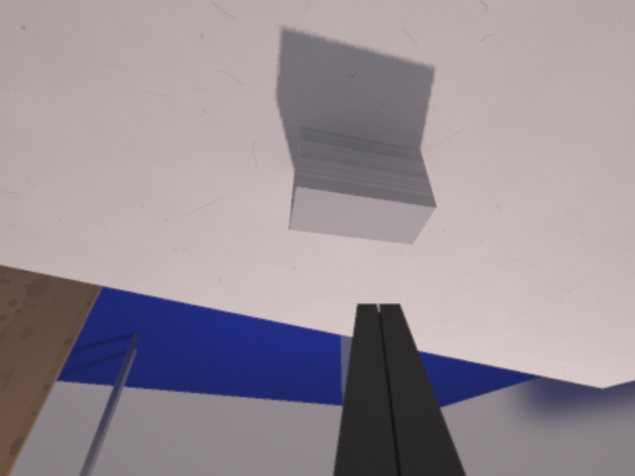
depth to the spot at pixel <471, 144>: 8.8 in
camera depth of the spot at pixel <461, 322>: 18.1 in
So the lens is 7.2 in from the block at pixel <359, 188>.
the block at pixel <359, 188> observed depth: 7.2 in
